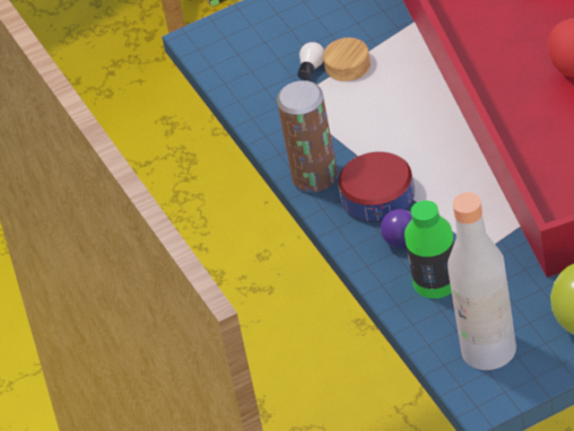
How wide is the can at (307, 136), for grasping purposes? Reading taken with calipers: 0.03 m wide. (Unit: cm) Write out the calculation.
Physical size = 3.0 cm (your figure)
So the width is 3.0 cm.
